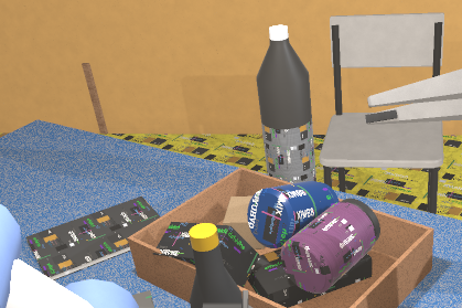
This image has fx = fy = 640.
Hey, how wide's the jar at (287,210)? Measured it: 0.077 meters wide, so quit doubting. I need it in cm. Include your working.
True size = 7.7 cm (from the question)
There's nothing to calculate: the width is 7.7 cm.
